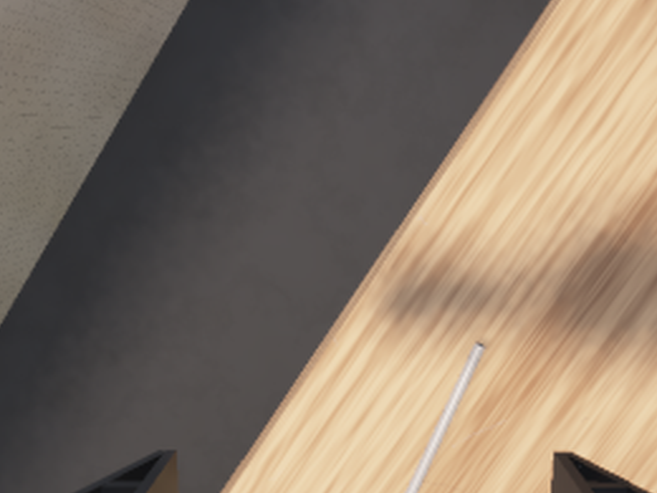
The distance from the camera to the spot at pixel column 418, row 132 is 38 in.
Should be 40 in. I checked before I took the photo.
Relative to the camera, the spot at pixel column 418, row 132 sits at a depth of 40 in.
